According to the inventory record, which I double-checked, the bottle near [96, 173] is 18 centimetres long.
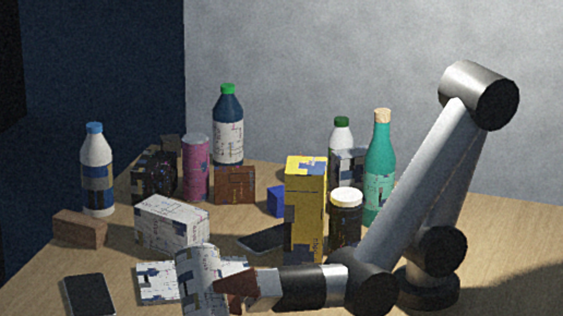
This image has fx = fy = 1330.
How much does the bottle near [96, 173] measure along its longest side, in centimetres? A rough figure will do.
18 centimetres.
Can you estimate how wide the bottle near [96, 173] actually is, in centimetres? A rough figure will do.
6 centimetres.
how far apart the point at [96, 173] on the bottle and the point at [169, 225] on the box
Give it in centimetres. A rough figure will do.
21 centimetres.
